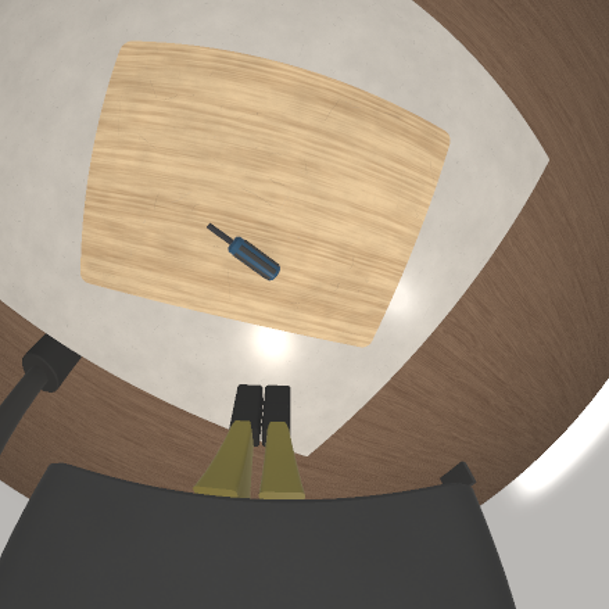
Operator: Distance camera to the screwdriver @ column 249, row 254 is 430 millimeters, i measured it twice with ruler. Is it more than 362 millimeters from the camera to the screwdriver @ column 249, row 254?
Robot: yes
